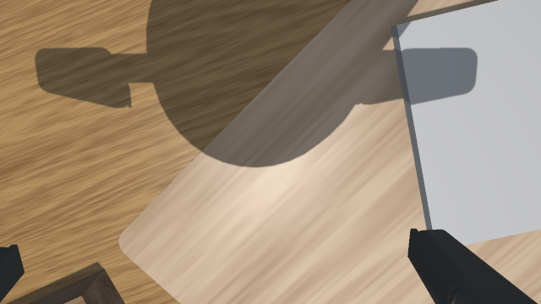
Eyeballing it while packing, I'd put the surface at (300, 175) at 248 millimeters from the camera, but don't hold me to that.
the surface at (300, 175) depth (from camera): 202 millimeters
